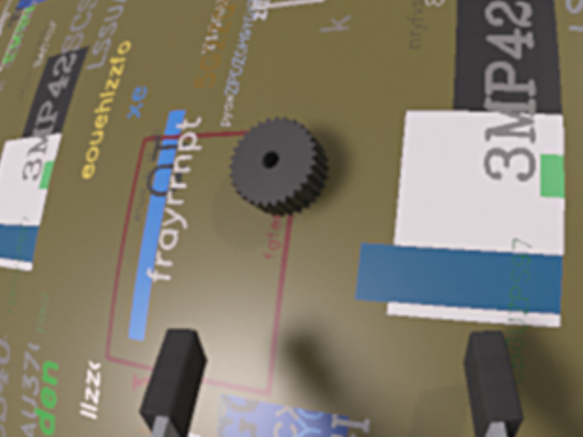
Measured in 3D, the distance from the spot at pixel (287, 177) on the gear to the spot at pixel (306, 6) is 9 cm.
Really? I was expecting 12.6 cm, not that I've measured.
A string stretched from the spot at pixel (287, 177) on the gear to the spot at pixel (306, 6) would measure 9 cm.
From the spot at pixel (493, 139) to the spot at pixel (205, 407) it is 14.6 cm.
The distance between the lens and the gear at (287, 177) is 17.2 cm.
